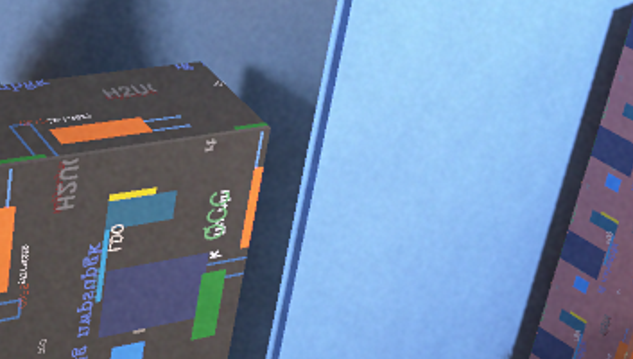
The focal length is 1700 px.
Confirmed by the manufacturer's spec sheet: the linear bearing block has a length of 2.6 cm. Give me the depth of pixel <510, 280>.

89.3 cm

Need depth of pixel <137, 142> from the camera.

62.2 cm

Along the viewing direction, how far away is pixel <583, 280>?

89.1 cm

